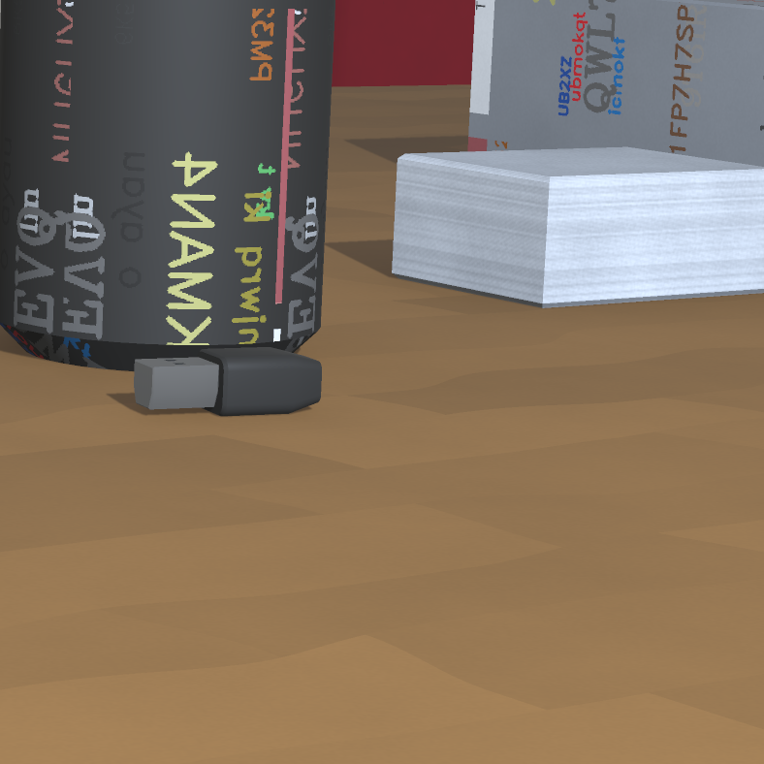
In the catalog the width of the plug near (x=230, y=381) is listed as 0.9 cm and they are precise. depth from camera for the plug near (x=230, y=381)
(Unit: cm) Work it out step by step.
Actual size ~ 0.9 cm (your figure)
Endpoints: (227, 348), (227, 415)
Size in the image = 415 - 348 = 67 px
Focal length ~ 3360 px
Depth = focal length * actual size / size in the image = 3360 * 0.9 / 67 = 45.1 cm
